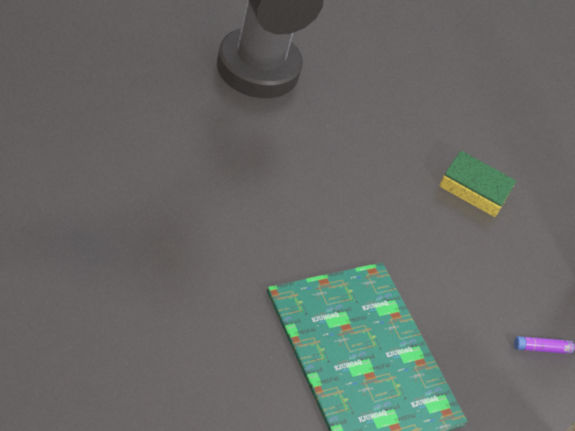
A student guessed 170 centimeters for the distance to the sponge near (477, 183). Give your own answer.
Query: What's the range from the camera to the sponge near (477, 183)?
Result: Approx. 143.2 centimeters.
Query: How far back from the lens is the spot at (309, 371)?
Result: Approx. 120 centimeters.
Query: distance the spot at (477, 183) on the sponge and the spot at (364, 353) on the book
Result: Approx. 34.3 centimeters.
